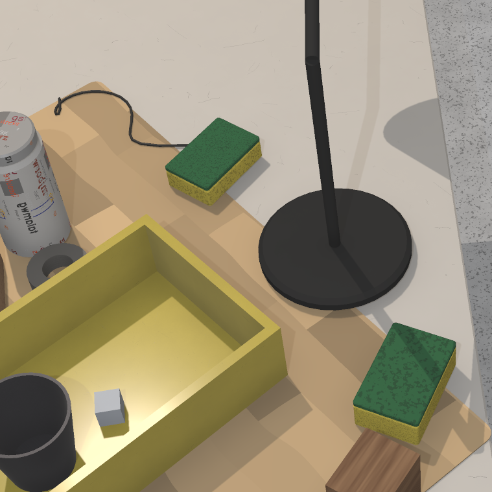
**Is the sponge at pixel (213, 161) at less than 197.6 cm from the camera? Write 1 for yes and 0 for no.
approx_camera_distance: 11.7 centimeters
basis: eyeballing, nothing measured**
1.

